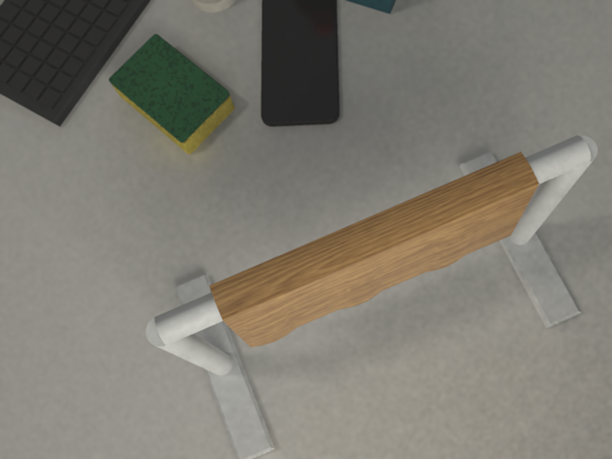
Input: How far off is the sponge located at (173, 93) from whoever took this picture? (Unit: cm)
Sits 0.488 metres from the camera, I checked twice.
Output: 48.8
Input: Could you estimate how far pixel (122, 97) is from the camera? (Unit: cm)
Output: 51.1
